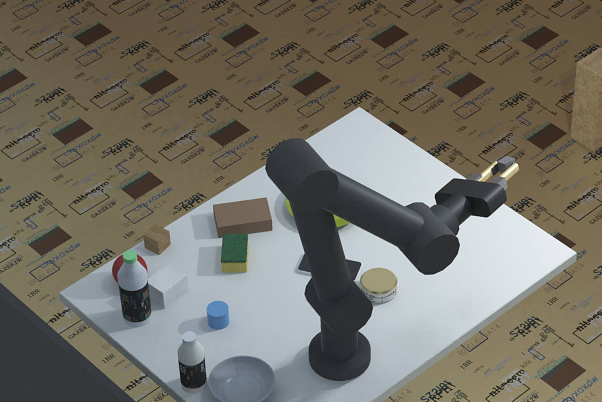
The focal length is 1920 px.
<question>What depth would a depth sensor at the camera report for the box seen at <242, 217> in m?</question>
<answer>4.49</answer>
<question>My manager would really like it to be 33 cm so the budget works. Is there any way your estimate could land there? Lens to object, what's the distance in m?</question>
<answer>4.49</answer>
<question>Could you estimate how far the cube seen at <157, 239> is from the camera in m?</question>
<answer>4.44</answer>
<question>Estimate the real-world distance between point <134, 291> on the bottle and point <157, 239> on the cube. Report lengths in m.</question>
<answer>0.25</answer>
